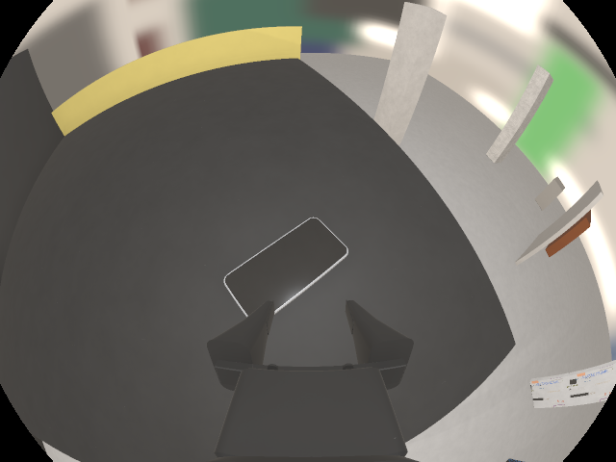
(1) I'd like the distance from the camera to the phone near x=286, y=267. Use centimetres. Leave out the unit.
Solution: 24.4
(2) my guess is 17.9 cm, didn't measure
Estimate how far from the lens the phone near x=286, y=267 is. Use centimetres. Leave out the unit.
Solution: 24.4
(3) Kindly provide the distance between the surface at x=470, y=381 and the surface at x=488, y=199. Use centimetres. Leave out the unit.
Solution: 192.9
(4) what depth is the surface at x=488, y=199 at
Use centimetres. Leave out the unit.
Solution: 141.9
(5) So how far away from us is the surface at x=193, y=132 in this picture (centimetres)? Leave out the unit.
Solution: 39.4
